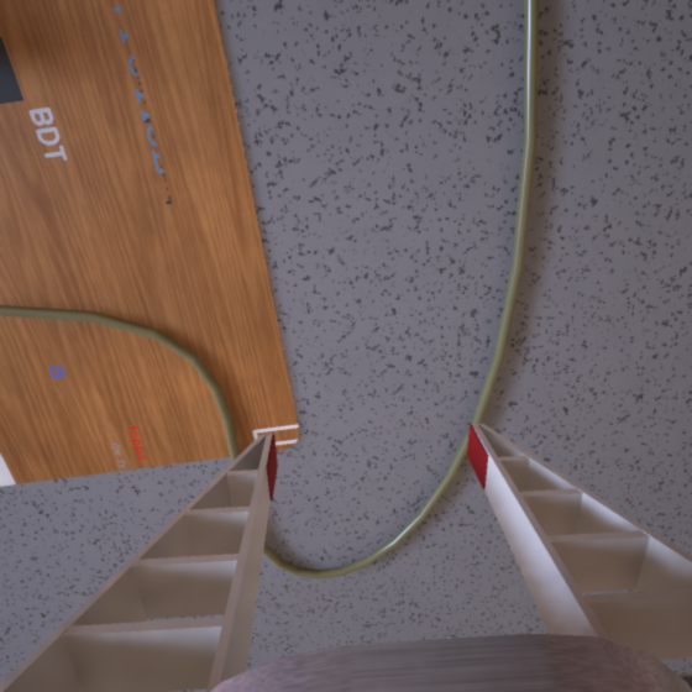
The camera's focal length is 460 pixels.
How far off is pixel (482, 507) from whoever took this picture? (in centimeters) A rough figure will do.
Approximately 30 centimetres

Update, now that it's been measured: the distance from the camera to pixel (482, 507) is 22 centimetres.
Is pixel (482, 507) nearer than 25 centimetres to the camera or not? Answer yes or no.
Yes

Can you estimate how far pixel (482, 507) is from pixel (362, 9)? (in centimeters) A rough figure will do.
Approximately 21 centimetres

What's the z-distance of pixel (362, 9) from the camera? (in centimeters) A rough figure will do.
Approximately 14 centimetres

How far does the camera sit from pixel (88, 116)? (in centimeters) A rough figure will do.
Approximately 15 centimetres

